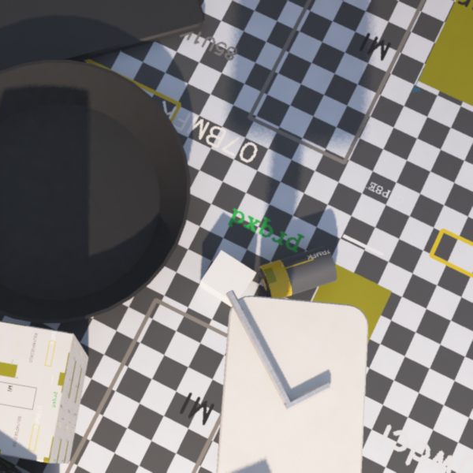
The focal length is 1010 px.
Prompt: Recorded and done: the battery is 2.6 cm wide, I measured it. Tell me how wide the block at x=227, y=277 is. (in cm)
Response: 3

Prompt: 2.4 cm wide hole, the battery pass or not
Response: No

